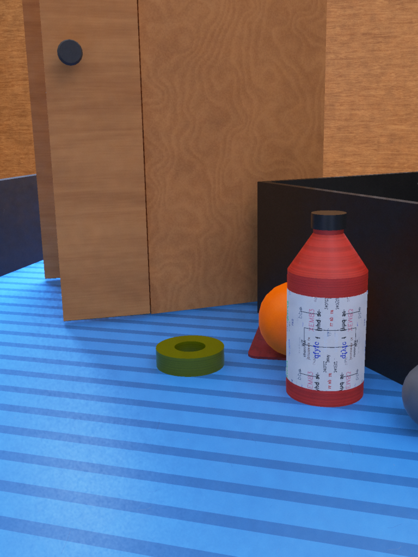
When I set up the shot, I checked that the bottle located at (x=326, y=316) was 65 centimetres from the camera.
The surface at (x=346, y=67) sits 491 centimetres from the camera.
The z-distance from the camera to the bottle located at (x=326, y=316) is 65 centimetres.
